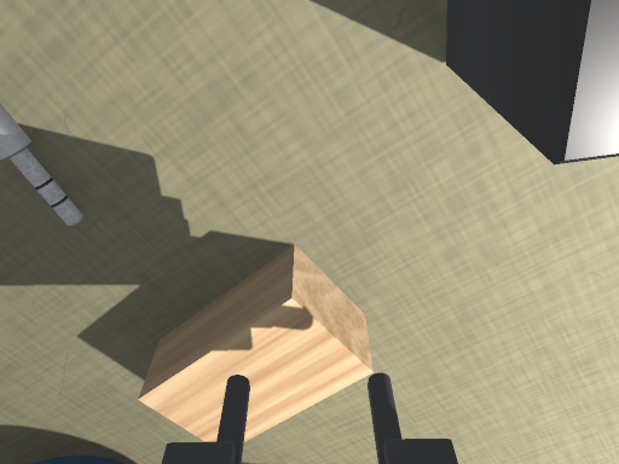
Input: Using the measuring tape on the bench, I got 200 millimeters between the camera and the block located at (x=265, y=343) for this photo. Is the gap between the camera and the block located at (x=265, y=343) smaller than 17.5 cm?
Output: No
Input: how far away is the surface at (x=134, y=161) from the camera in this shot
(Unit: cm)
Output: 20 cm from the camera.
